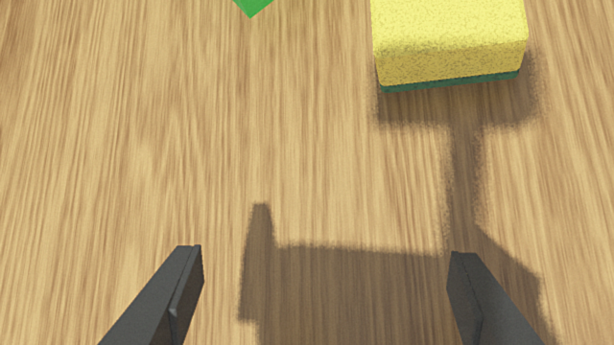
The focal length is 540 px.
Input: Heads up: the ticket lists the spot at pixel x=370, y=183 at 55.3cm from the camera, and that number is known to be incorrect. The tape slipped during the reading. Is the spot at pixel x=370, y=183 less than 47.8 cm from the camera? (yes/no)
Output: Yes
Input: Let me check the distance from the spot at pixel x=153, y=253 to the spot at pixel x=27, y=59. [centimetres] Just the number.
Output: 14.9
